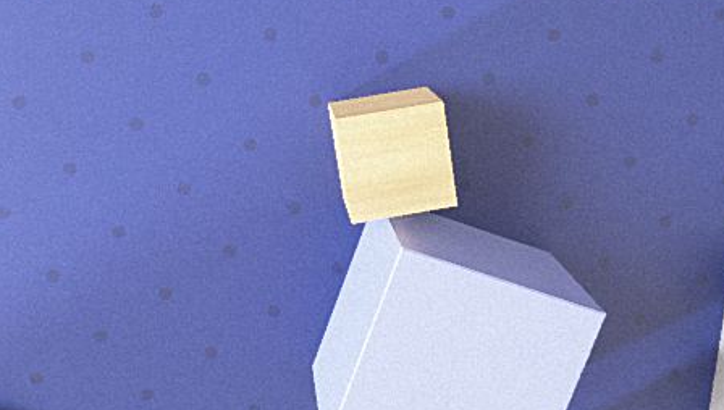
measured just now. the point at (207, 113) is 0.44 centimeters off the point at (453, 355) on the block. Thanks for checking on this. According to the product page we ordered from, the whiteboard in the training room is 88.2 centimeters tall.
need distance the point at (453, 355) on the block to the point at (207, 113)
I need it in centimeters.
It looks closer to 9.6 centimeters, so I'd double-check that 0.44 centimeters.
